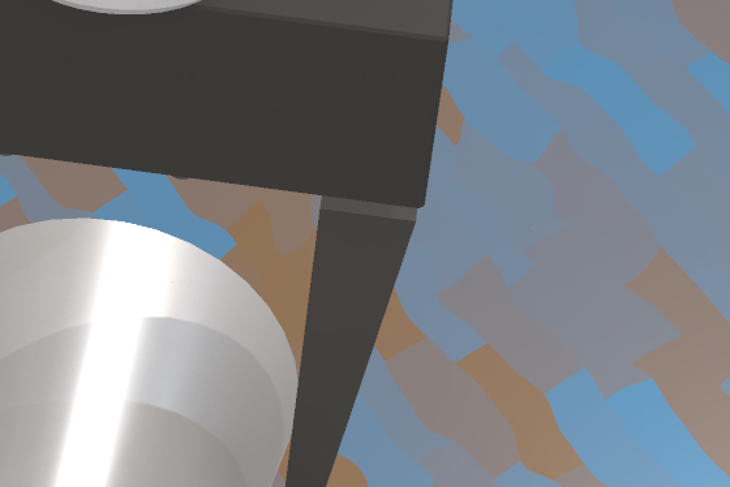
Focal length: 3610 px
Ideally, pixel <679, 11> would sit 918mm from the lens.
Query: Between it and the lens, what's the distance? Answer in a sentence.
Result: The depth is 1998mm.
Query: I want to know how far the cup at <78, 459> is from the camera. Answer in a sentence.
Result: That's 720mm.
